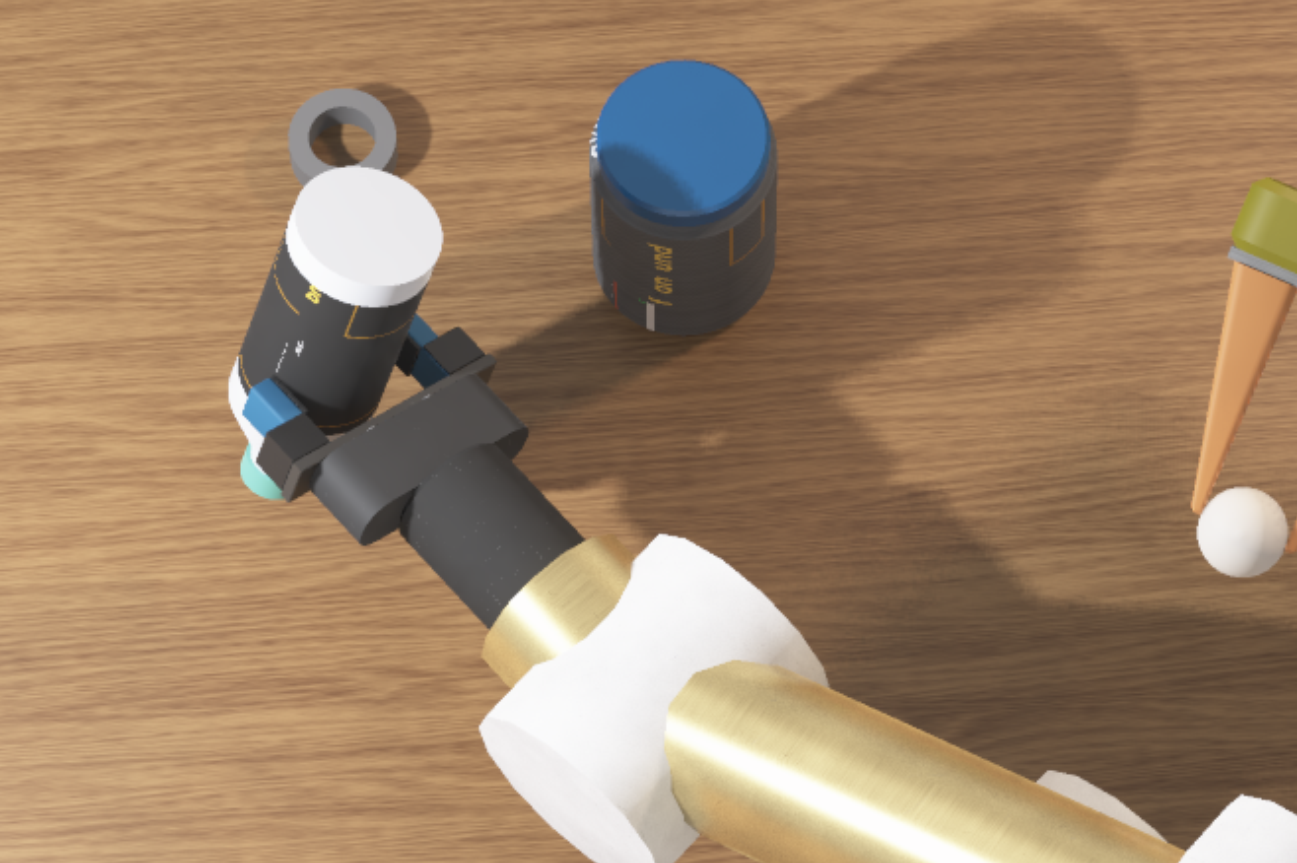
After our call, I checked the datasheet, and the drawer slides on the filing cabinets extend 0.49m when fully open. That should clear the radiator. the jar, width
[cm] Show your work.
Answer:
Depth ≈ 330.4 cm
Endpoints: (592, 197), (775, 197)
Apparent size = 775 - 592 = 183 px
Focal length ≈ 7220 px
Actual size = depth · apparent size / focal length = 330.4 · 183 / 7220 = 8.4 cm
